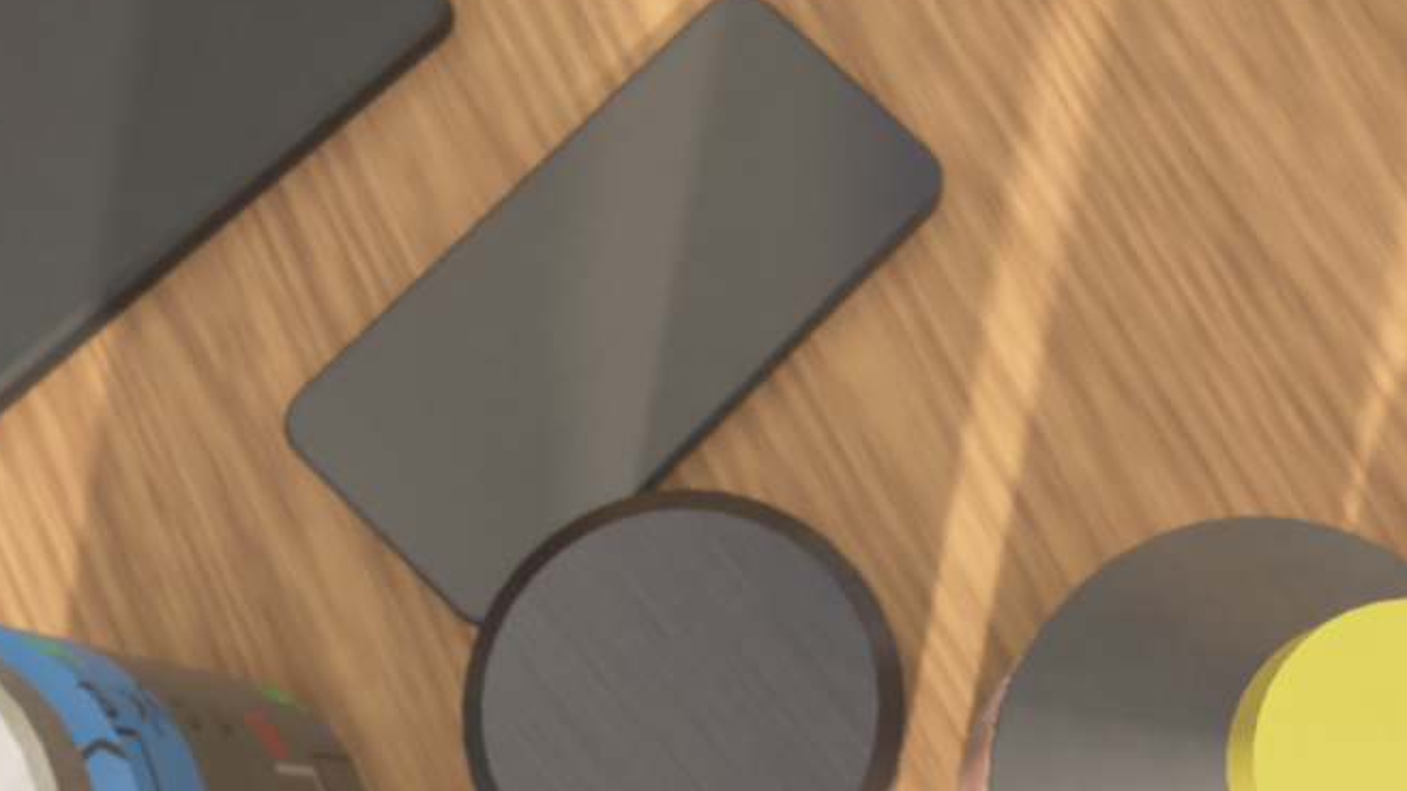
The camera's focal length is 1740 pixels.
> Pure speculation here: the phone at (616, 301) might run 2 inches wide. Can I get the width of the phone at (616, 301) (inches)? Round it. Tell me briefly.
Maybe 3 inches.
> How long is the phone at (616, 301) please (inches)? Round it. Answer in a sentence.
It's 6 inches long.
